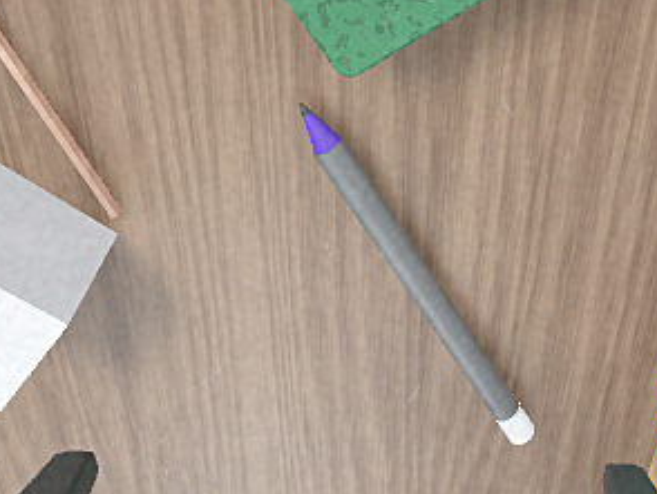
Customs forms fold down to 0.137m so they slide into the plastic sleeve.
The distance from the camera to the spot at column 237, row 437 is 0.262m.
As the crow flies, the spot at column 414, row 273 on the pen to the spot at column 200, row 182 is 0.057m.
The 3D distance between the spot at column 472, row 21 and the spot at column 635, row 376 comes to 0.116m.
